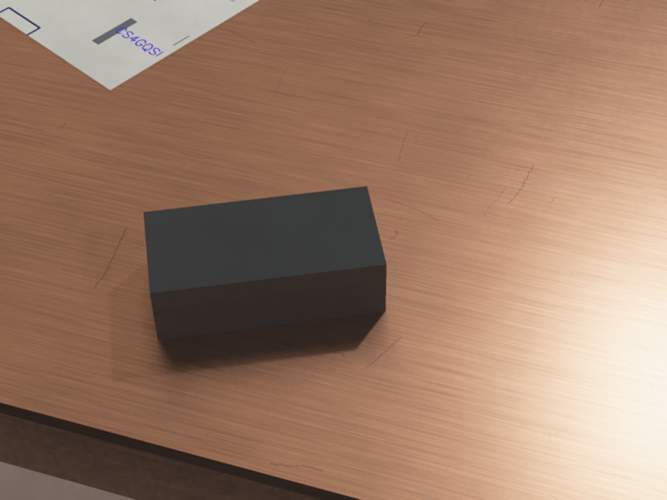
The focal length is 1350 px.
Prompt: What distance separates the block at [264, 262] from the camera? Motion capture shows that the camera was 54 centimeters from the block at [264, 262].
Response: 54 centimeters

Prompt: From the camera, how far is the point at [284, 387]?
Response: about 53.1 centimeters

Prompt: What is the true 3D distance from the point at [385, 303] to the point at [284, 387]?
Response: about 5.7 centimeters

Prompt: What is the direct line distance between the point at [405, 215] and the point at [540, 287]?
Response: about 7 centimeters

